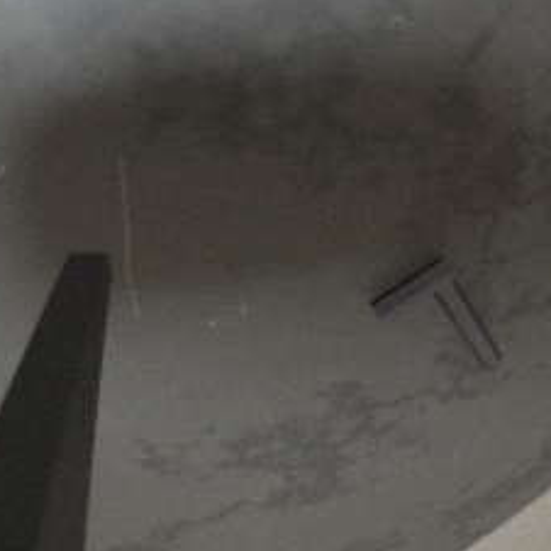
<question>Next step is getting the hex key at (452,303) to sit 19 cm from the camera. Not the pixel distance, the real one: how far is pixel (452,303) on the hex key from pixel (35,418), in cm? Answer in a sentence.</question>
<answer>The straight-line distance between pixel (452,303) on the hex key and pixel (35,418) is 10 cm.</answer>
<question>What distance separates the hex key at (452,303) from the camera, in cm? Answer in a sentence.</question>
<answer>The hex key at (452,303) has a depth from the camera of 15 cm.</answer>
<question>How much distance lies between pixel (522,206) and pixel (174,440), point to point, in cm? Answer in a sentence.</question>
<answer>The segment joining pixel (522,206) and pixel (174,440) has a length of 11 cm.</answer>
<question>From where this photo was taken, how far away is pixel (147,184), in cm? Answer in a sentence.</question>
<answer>Pixel (147,184) is at a depth of 11 cm.</answer>
